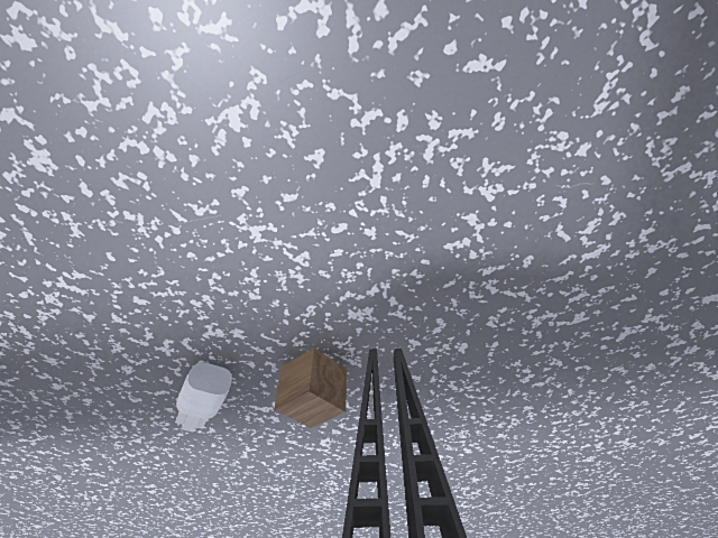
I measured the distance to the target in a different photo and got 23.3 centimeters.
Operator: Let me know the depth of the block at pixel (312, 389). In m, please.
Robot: 0.135 m
